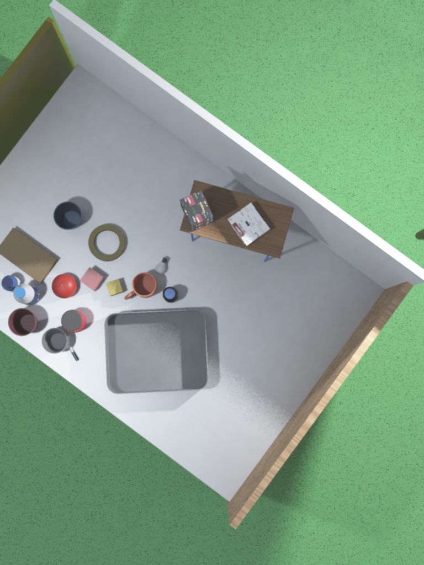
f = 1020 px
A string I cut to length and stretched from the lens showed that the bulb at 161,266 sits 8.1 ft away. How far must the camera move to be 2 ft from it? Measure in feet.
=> 6.1
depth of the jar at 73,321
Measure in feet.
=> 7.9
